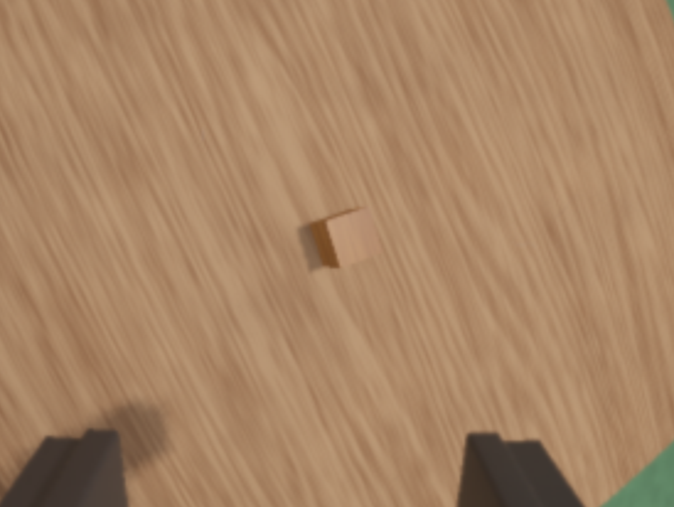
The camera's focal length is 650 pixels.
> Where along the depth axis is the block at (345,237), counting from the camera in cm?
23.7
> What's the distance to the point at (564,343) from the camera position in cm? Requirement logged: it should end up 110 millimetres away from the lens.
30
